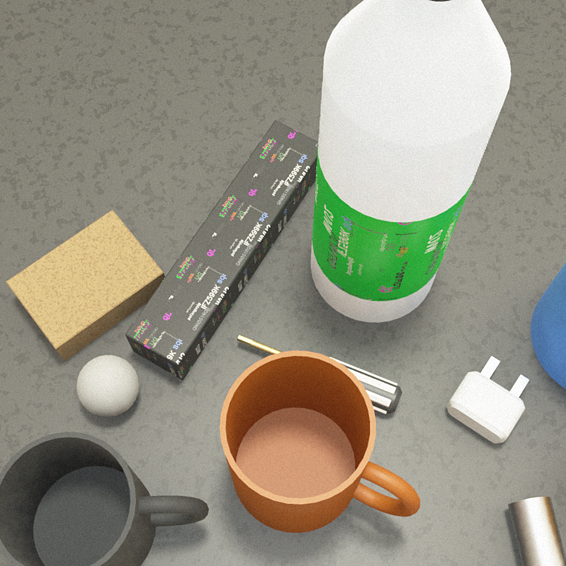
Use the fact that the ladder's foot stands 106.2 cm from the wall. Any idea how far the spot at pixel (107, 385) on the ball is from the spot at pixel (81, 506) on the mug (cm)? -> About 7.9 cm.
